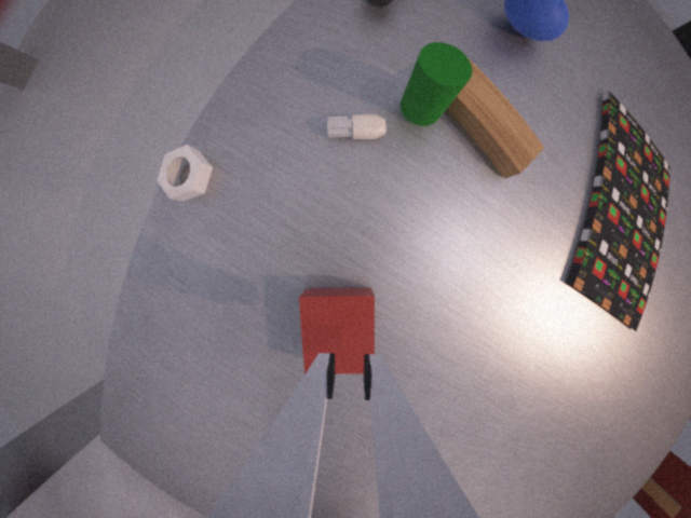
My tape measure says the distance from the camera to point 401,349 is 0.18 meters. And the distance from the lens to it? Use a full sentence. Point 401,349 has a depth from the camera of 0.18 meters.
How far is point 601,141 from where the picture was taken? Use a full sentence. Seen from the camera, point 601,141 lies at a depth of 0.157 meters.
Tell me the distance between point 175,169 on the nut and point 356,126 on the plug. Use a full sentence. The direct distance between point 175,169 on the nut and point 356,126 on the plug works out to 0.128 meters.
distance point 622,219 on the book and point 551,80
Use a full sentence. The distance from point 622,219 on the book to point 551,80 is 0.138 meters.
